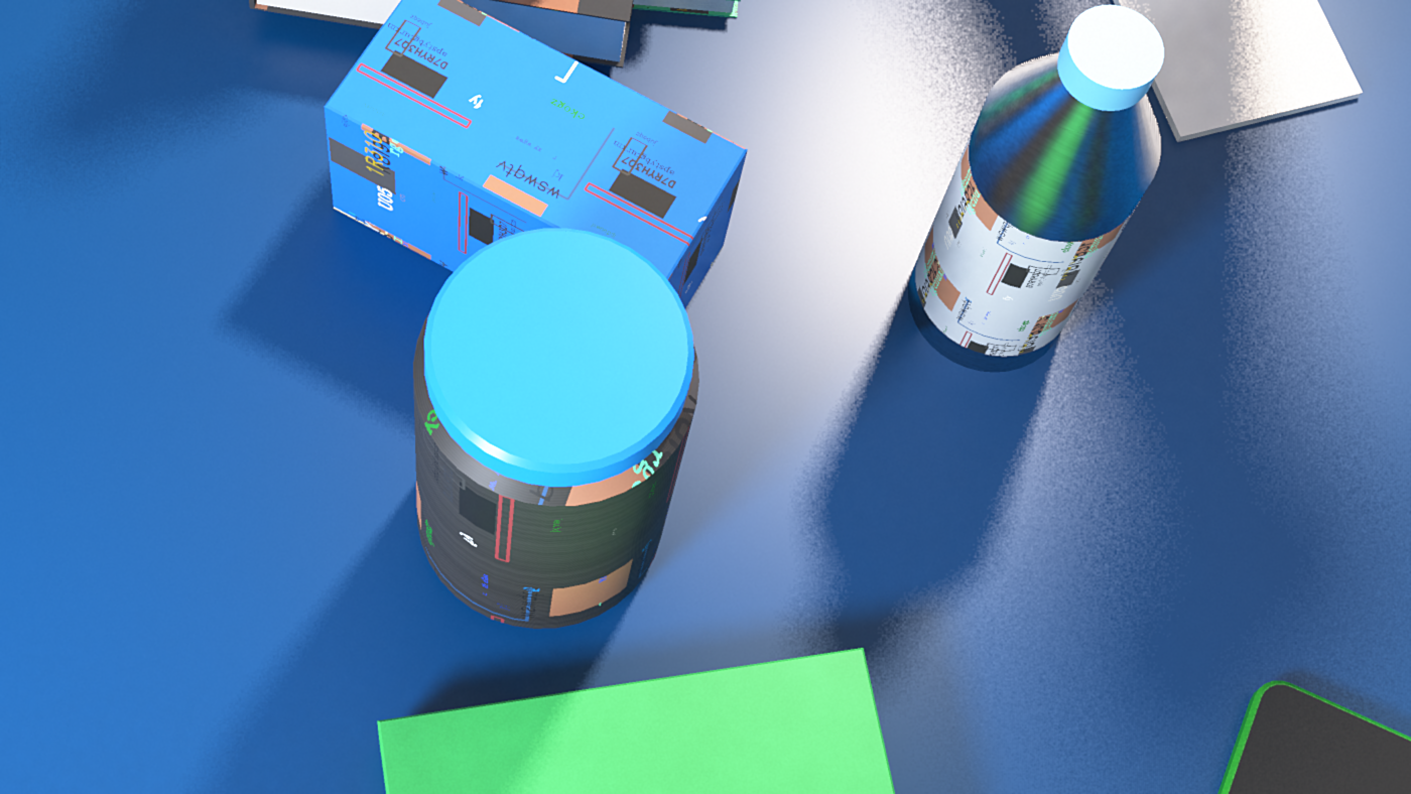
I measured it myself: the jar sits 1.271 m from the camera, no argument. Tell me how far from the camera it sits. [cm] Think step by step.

Distance from the camera ≈ 127.1 cm (given)
No estimate is needed, so the answer is 127.1 cm.
